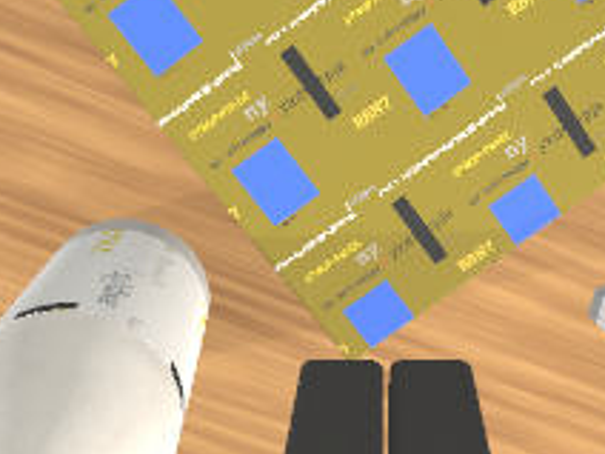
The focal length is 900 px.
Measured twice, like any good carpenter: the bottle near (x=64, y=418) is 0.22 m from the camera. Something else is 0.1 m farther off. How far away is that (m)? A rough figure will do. 0.32
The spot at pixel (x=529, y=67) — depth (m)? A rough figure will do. 0.25
